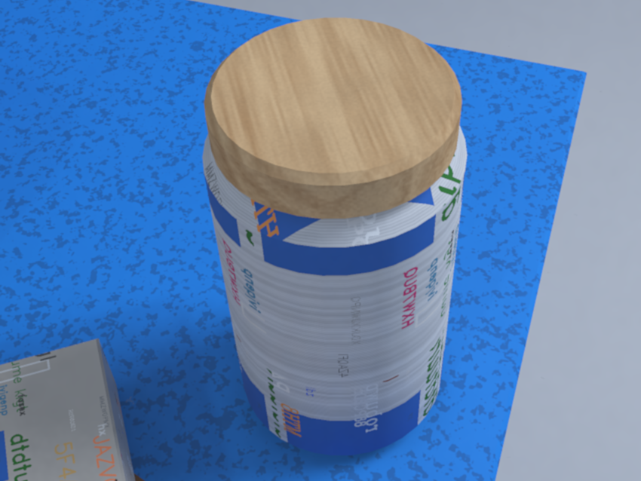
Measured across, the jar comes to 64 mm.
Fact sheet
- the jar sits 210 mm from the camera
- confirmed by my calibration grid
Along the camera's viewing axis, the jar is 210 mm out.
